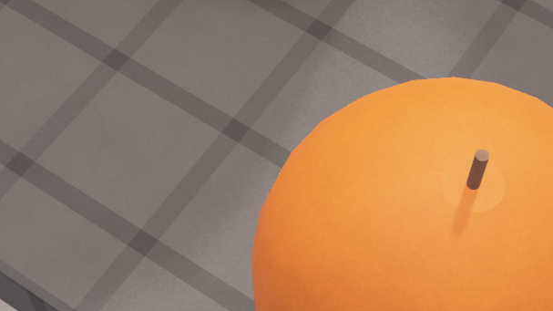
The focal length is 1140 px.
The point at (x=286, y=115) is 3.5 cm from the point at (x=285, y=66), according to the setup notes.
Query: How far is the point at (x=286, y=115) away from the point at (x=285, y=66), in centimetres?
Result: 3.5 cm
